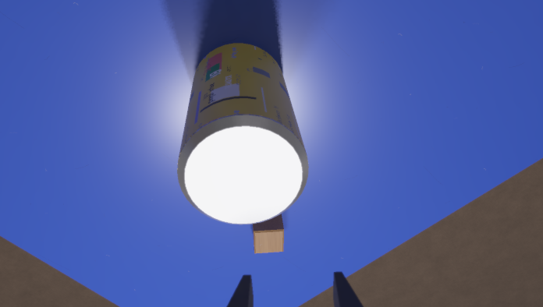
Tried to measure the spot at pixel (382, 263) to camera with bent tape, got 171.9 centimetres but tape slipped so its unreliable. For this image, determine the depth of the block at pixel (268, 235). 36.1 centimetres or so.
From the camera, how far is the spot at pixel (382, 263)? Roughly 155.3 centimetres.
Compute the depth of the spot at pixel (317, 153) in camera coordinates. Looks like 35.4 centimetres.
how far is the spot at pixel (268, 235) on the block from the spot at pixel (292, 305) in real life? It comes to 12.7 centimetres.
